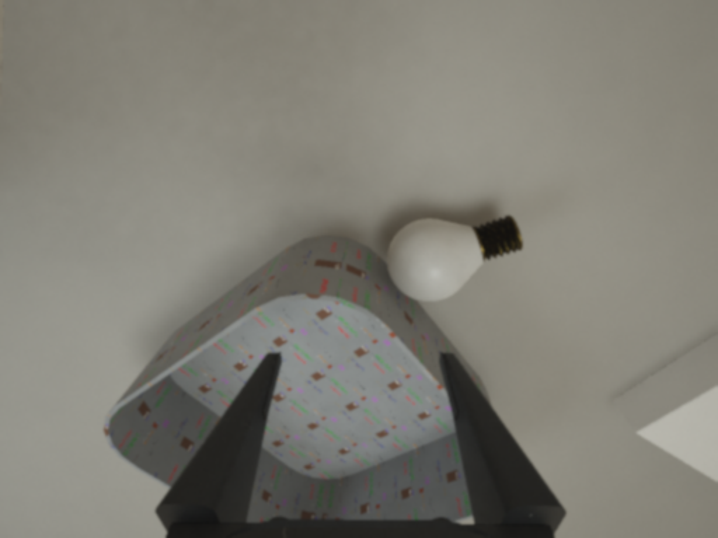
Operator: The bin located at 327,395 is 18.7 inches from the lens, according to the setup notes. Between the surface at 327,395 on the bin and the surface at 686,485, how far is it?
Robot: 23.3 inches
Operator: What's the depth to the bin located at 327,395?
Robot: 18.7 inches
